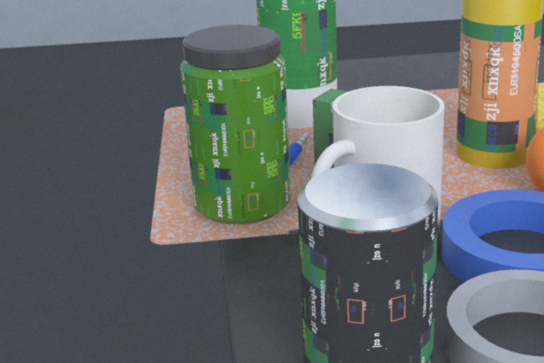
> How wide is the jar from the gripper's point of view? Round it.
roughly 7 cm
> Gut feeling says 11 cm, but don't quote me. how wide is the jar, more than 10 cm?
no
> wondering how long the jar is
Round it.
roughly 15 cm
